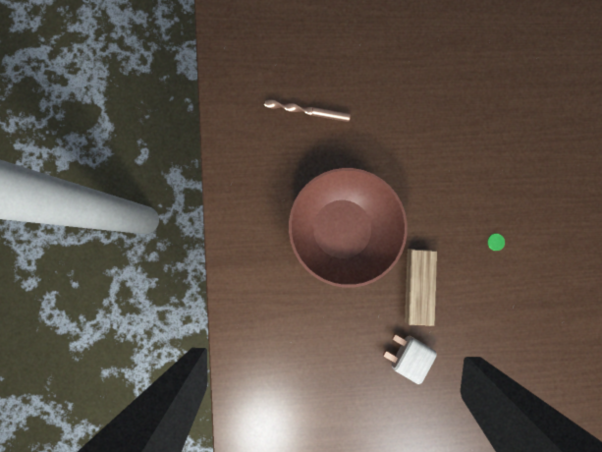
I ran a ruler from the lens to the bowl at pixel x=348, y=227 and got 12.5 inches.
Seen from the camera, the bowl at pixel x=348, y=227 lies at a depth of 12.5 inches.
